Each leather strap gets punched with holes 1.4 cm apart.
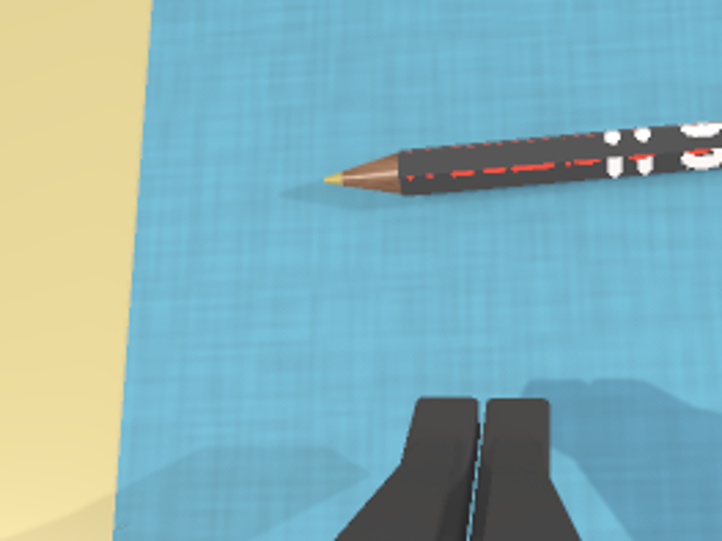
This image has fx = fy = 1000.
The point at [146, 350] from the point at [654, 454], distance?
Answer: ~9.2 cm
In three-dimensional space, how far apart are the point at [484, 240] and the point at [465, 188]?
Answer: ~1 cm
